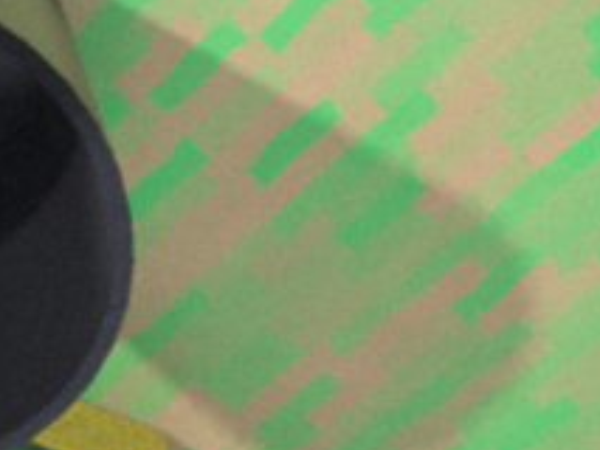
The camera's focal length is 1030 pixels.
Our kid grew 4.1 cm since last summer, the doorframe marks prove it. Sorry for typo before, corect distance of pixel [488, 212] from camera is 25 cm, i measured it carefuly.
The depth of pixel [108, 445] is 24.5 cm.
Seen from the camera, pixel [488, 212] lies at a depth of 25 cm.
